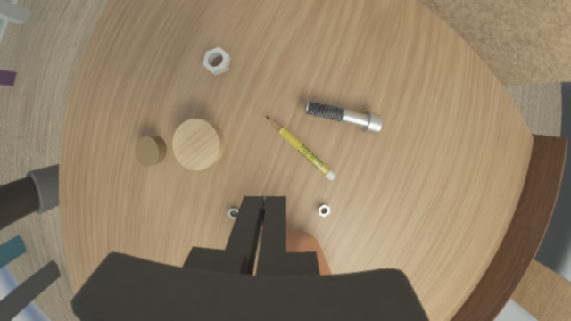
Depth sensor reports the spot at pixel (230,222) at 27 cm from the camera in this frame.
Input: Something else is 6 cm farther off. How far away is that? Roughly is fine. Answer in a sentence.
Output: It works out to 33 cm.
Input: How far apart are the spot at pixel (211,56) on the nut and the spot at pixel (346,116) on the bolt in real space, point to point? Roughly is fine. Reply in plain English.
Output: Straight-line distance, the spot at pixel (211,56) on the nut to the spot at pixel (346,116) on the bolt: 18 cm.
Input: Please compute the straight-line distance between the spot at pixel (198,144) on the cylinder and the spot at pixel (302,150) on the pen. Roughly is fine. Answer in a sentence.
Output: As the crow flies, the spot at pixel (198,144) on the cylinder to the spot at pixel (302,150) on the pen is 12 cm.
